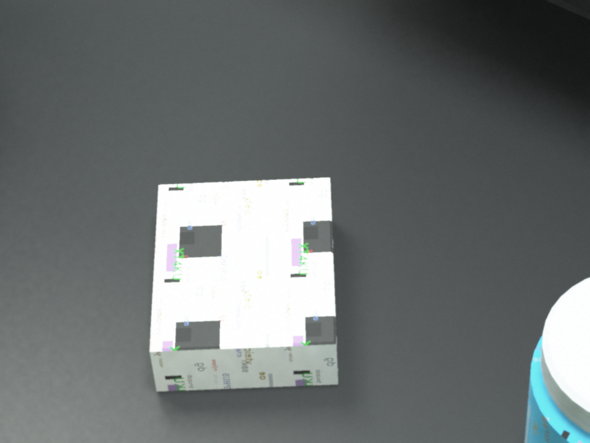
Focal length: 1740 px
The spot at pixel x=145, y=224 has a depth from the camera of 76.7 centimetres.
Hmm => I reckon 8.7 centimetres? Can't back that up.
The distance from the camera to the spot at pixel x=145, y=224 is 76.7 centimetres.
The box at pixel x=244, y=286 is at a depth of 70.4 centimetres.
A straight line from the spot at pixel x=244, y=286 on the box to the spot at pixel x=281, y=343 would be 3.4 centimetres long.
